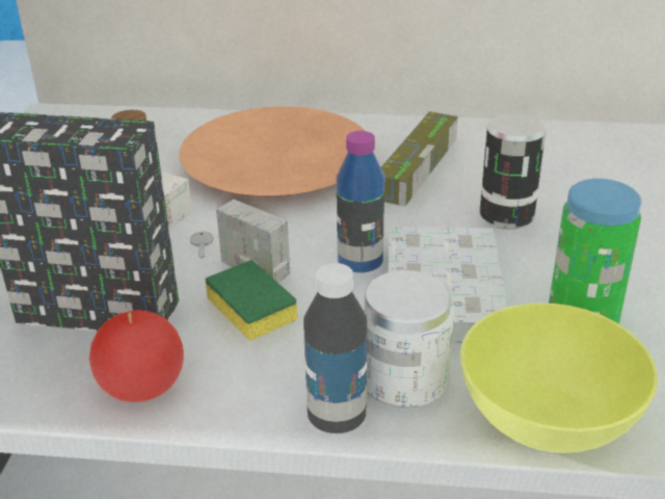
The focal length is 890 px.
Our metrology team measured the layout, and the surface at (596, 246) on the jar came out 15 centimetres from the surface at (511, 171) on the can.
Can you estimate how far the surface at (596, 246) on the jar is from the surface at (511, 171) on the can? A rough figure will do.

15 centimetres

